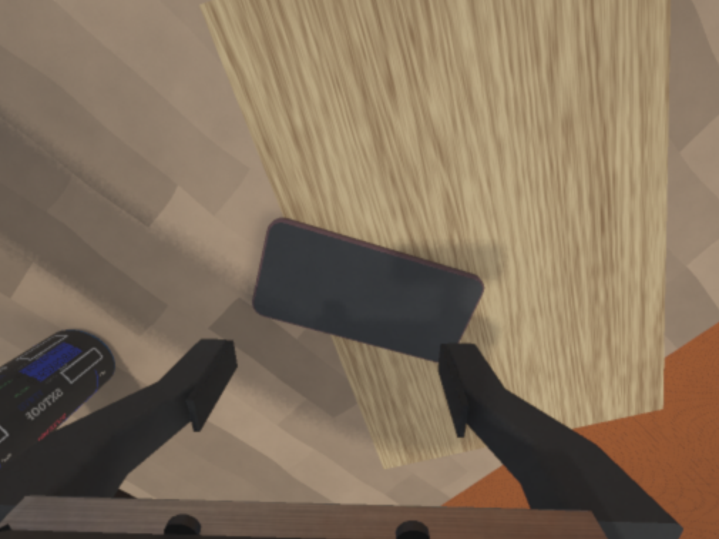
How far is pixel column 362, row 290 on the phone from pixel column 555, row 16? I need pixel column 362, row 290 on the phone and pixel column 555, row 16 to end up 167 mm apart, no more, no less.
About 194 mm.
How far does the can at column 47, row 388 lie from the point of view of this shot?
About 211 mm.
